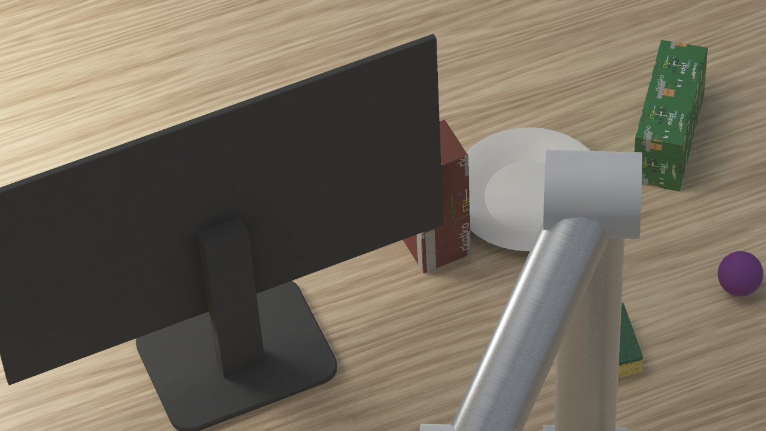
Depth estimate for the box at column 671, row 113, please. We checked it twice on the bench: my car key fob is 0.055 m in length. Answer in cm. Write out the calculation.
Physical size: about 19.1 cm
Endpoints: (652, 186), (687, 44)
Size in the image = sqrt((687 - 652)^2 + (186 - 44)^2) = 146 px
Focal length: about 2840 px
Distance = focal length * physical size / size in the image = 2840 * 19.1 / 146 = 371.5 cm
